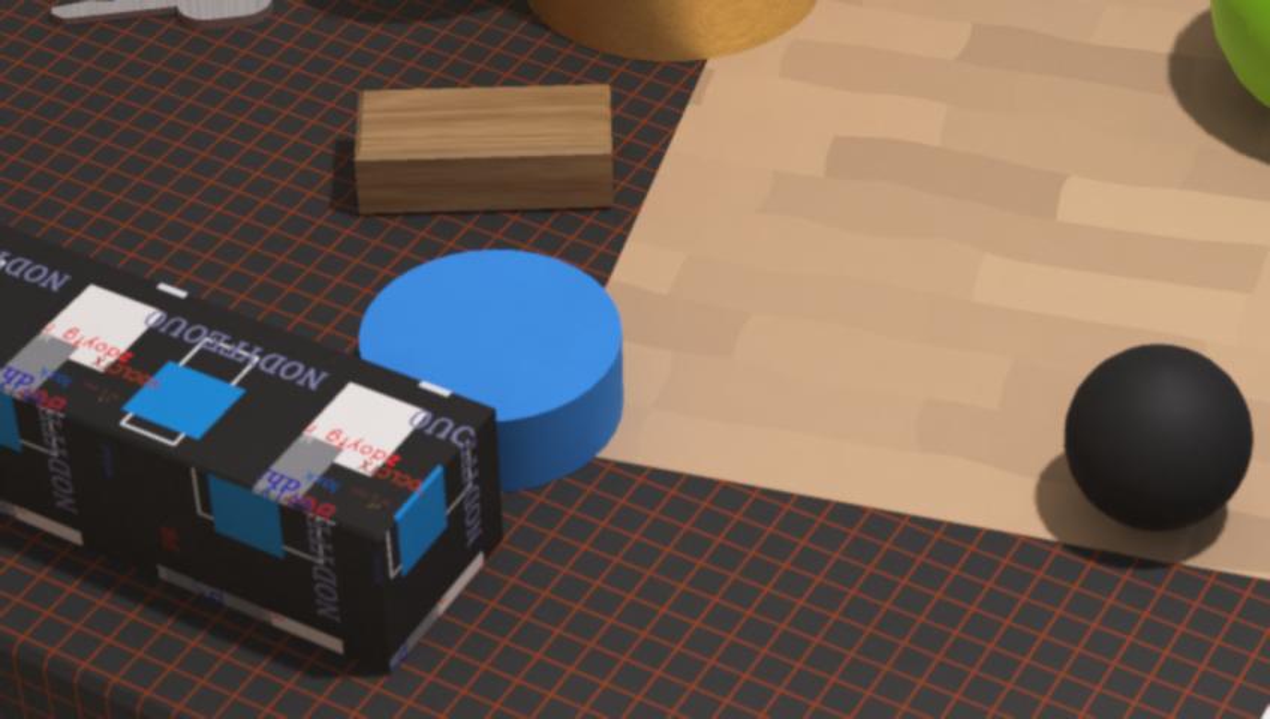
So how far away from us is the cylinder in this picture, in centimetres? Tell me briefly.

Approximately 71 cm.

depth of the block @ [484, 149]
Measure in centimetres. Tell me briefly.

About 76.9 cm from the camera.

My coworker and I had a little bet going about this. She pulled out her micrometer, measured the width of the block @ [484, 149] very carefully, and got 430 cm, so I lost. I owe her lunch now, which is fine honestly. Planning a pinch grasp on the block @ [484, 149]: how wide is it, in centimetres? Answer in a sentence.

About 3 cm, going by the photo. Is 430 cm a typo?

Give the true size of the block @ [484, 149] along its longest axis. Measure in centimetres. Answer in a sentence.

I'd say 6 cm.

